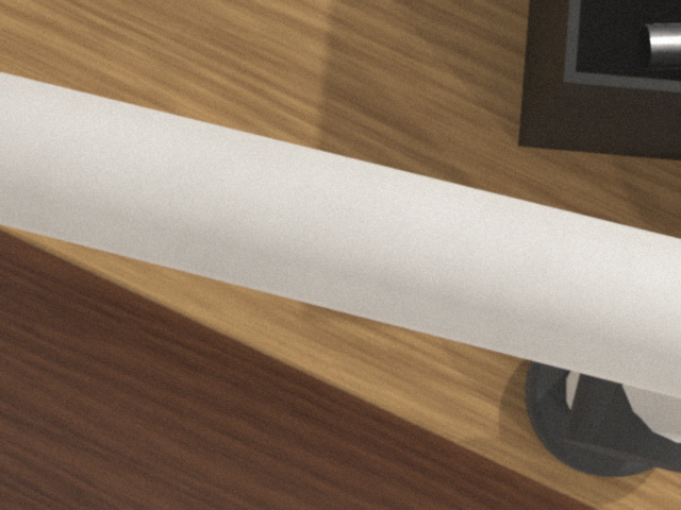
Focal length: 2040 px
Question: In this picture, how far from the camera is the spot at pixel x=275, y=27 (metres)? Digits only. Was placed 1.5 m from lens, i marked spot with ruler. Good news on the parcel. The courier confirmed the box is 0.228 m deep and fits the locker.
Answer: 1.5

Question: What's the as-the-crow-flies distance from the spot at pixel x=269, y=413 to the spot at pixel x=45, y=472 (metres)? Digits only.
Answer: 0.259

